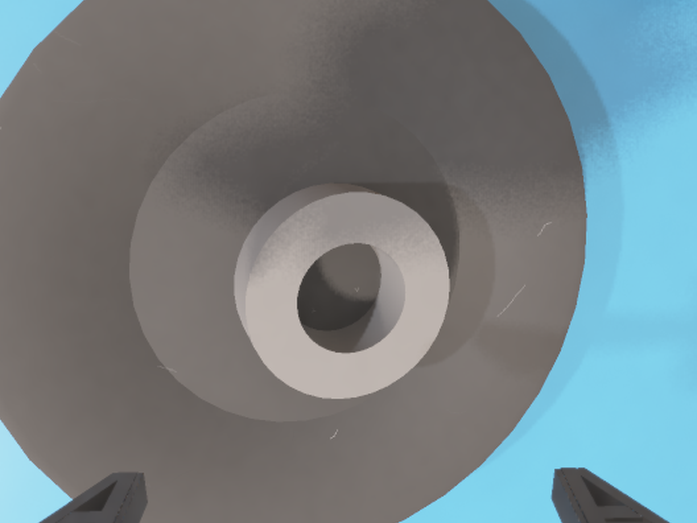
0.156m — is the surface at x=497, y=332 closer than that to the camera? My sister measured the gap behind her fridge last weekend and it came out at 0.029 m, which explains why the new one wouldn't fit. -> no
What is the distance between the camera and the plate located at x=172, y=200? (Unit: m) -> 0.178m
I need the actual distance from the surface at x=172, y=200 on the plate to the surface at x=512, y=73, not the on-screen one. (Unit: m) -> 0.104m
